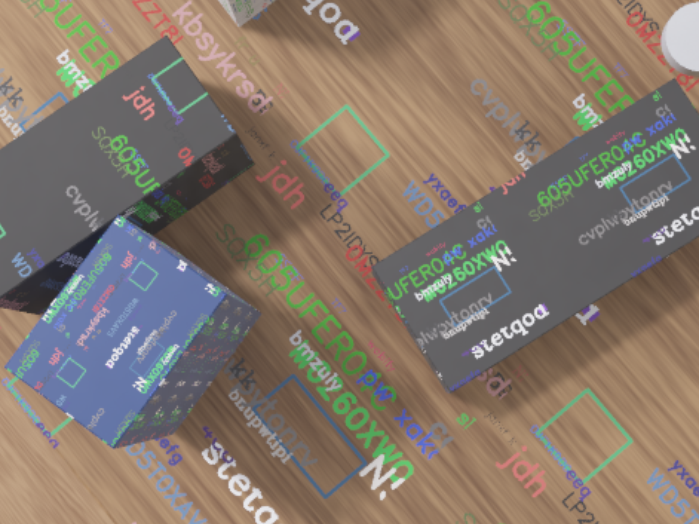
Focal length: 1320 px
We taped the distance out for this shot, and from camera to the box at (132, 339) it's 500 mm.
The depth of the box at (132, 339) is 500 mm.
